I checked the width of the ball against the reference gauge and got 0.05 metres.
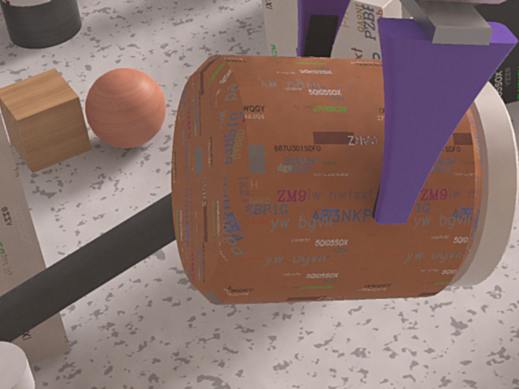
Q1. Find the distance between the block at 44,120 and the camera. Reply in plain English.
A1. That's 0.82 metres.

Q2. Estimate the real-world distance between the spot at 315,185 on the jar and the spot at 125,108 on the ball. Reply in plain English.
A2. I get 0.44 metres.

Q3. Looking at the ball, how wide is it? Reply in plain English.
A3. Using the given value, 0.05 metres.

